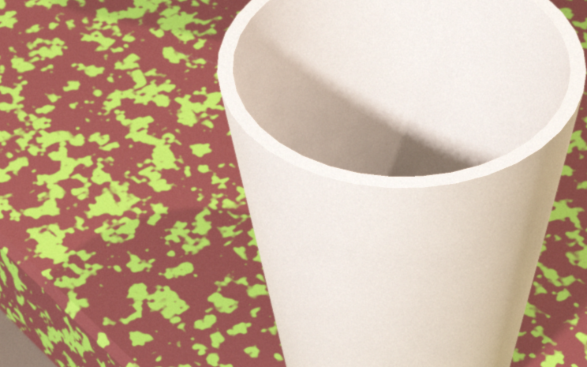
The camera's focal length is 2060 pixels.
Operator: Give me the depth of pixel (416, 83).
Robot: 17.6 inches
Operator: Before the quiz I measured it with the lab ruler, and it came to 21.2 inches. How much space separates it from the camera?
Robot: 21.2 inches
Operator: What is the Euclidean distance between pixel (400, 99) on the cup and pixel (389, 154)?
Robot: 0.7 inches
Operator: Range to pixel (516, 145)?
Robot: 20.8 inches
